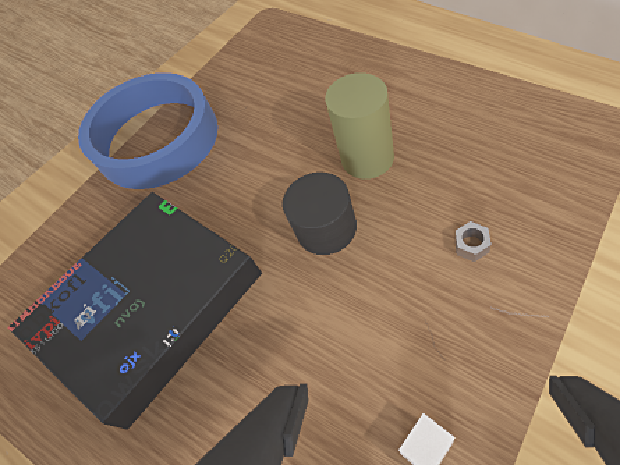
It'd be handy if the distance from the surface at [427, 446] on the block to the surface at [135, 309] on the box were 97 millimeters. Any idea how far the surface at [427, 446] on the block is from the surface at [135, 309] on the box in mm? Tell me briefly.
Straight line: 169 mm.
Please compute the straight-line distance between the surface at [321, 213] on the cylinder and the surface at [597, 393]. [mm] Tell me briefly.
Estimated: 181 mm.
